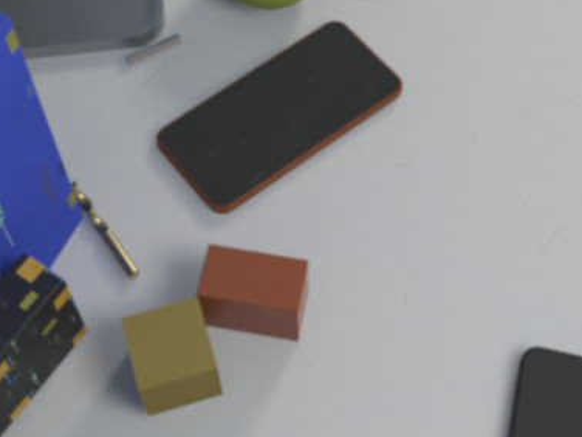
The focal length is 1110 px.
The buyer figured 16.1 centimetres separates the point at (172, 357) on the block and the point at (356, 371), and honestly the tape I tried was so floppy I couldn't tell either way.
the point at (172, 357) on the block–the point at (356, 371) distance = 10.7 centimetres
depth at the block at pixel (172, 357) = 58.2 centimetres
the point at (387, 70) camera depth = 70.8 centimetres
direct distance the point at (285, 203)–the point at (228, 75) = 10.3 centimetres
